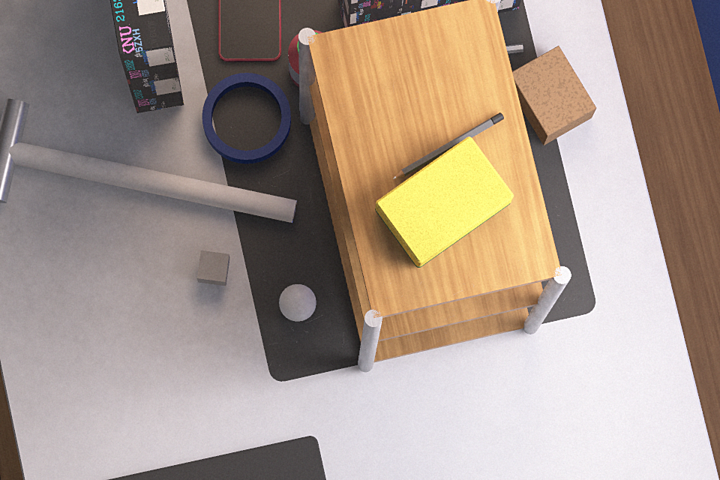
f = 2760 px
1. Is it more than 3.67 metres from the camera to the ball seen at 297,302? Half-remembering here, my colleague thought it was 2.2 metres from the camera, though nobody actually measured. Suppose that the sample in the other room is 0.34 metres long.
Nope
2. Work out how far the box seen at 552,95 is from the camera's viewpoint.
About 2.96 metres.
